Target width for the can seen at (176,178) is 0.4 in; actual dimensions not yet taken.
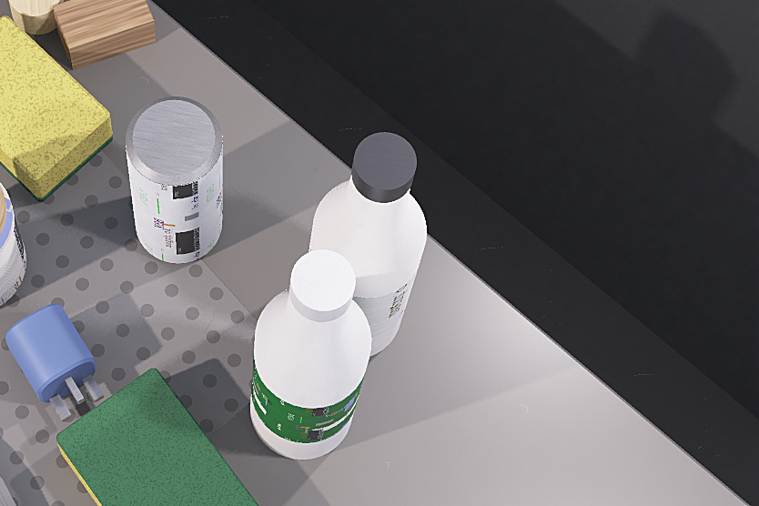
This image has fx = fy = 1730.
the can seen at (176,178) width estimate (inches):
2
